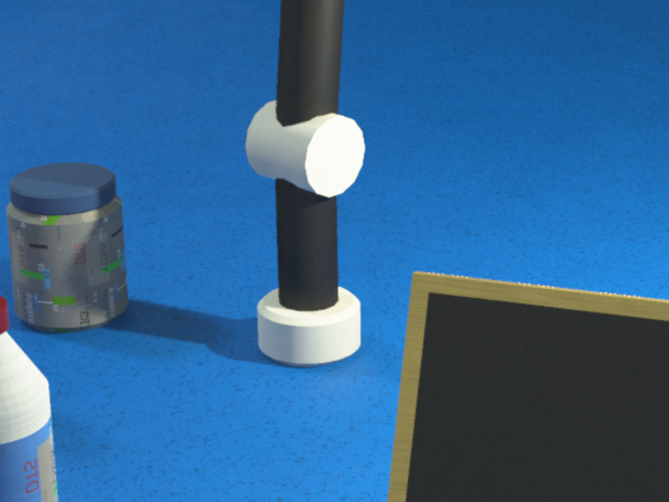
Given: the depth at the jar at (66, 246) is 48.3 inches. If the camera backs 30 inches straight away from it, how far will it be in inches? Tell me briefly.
That comes to 78.3 inches.
